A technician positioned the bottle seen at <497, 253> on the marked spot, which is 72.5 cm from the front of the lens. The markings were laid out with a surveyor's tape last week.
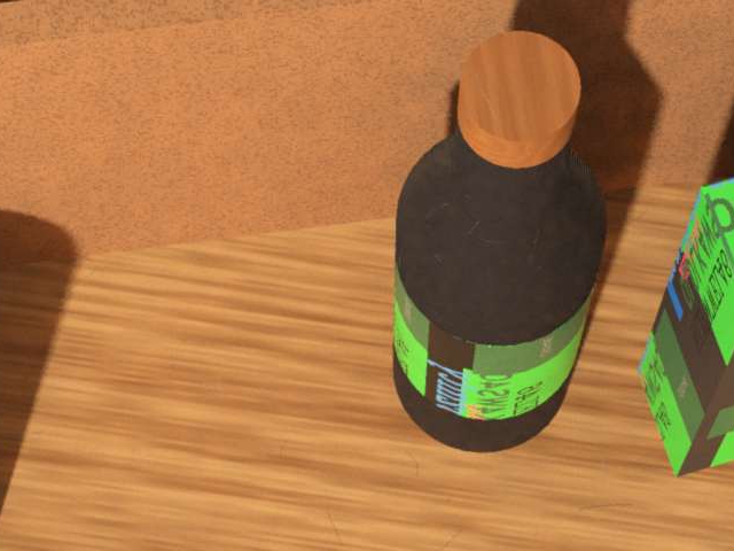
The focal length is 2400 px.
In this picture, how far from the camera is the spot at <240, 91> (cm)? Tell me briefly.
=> 79.8 cm.
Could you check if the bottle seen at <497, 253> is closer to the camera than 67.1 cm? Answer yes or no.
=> no
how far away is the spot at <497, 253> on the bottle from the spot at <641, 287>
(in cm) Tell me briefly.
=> 20.3 cm
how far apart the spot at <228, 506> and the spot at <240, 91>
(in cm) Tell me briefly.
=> I get 17.3 cm.
